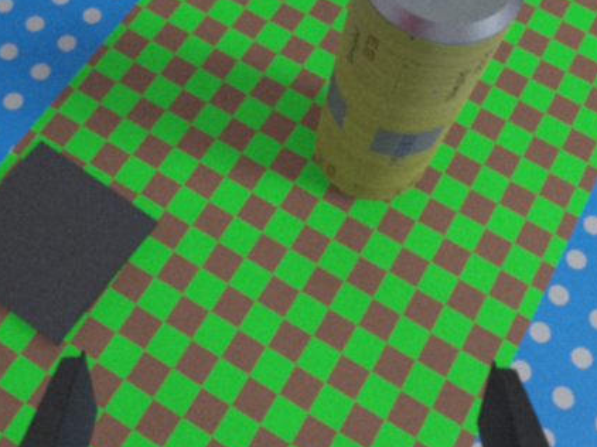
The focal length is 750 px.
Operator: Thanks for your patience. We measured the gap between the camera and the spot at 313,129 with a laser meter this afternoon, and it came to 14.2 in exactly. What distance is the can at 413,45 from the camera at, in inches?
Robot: 9.1 in.
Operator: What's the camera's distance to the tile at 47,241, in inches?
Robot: It's 12.8 in away.
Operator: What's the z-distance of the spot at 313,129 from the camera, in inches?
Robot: The answer is 14.2 in.
